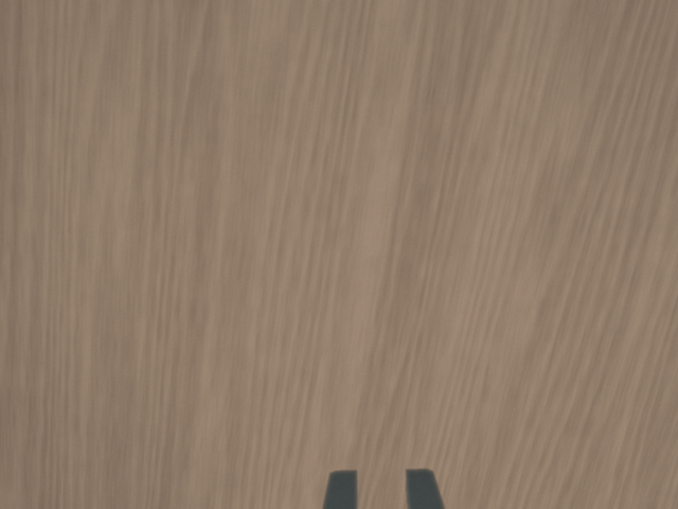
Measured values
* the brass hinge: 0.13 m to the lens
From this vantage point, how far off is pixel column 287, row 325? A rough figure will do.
0.25 m
